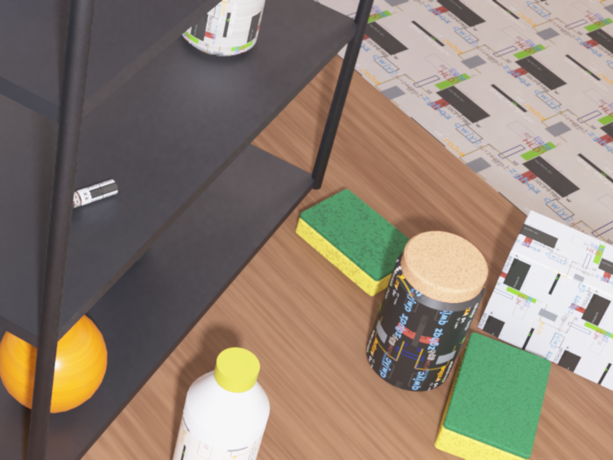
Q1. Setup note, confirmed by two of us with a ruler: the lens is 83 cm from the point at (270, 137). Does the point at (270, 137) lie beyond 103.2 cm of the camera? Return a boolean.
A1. false

